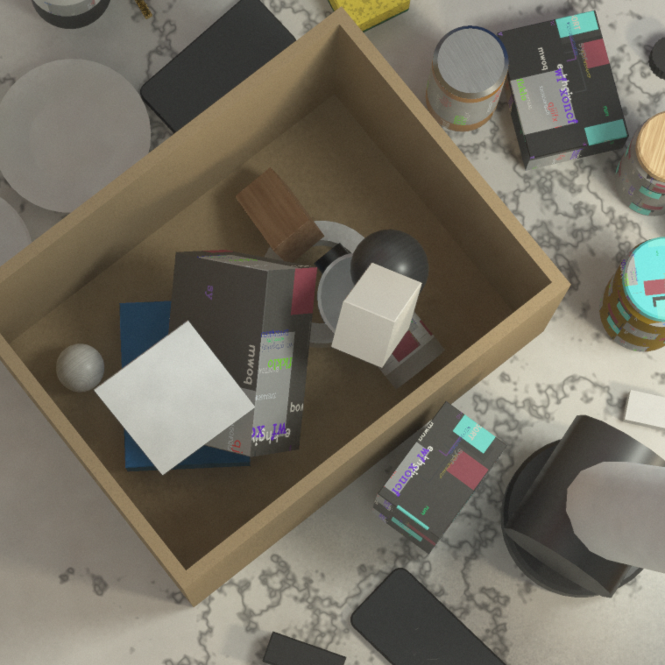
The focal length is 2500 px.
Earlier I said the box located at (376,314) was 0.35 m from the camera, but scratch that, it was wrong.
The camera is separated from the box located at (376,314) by 2.03 m.
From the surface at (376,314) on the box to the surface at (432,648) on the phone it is 0.34 m.
